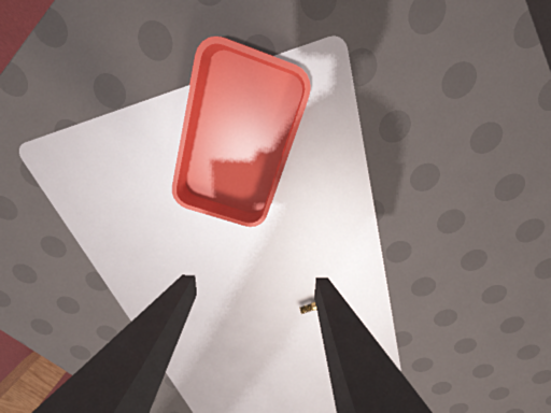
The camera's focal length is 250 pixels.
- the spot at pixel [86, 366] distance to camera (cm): 8.9
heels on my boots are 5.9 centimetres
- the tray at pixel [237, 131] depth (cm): 19.2
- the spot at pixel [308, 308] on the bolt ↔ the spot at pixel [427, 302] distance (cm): 12.2
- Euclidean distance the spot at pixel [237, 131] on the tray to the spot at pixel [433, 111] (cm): 14.7
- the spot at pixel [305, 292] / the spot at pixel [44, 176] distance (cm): 25.4
